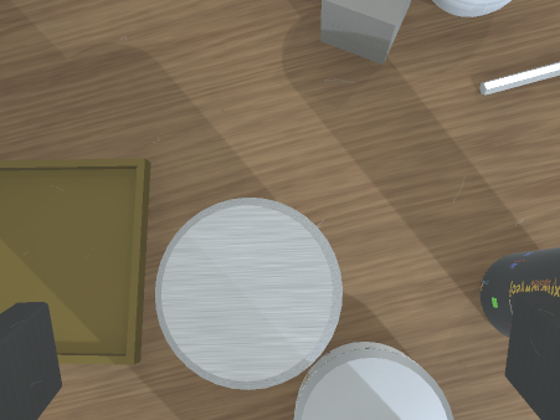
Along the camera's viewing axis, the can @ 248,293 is 6.4 inches out.
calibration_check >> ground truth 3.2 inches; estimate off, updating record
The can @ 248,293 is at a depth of 3.2 inches.
